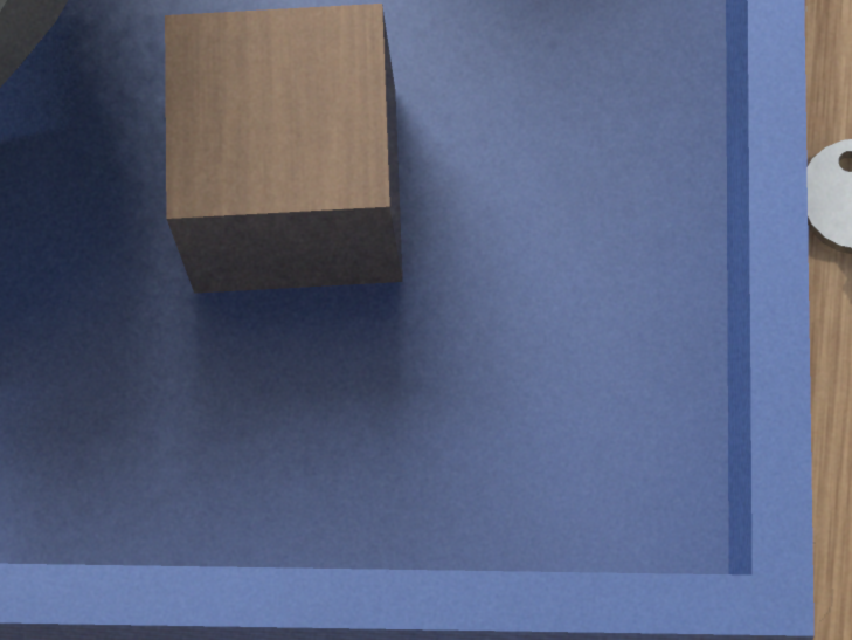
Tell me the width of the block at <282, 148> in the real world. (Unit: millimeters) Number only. 38
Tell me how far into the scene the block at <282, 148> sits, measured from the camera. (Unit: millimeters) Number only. 484
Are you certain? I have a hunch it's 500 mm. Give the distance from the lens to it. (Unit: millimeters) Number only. 484
